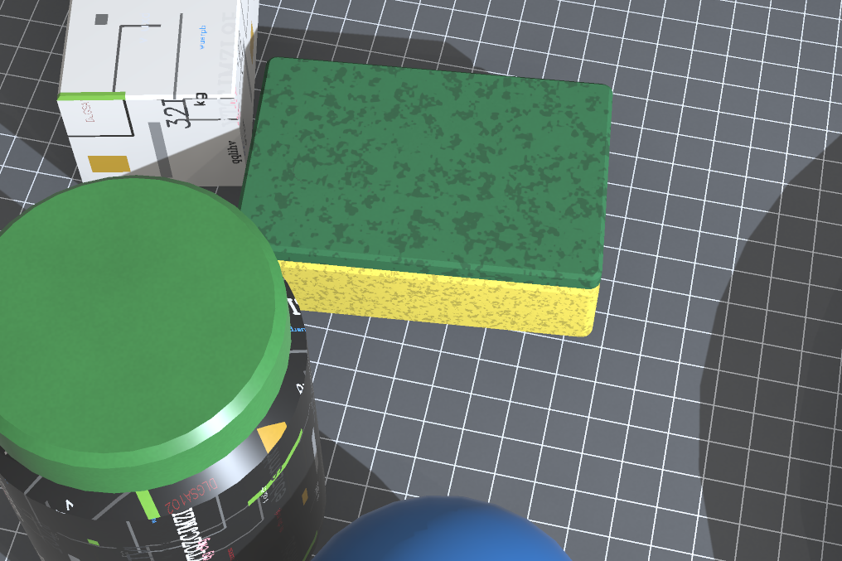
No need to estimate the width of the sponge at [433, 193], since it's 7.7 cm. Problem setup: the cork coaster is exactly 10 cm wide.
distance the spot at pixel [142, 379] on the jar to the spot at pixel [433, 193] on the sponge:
10.5 cm
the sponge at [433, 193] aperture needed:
7.7 cm
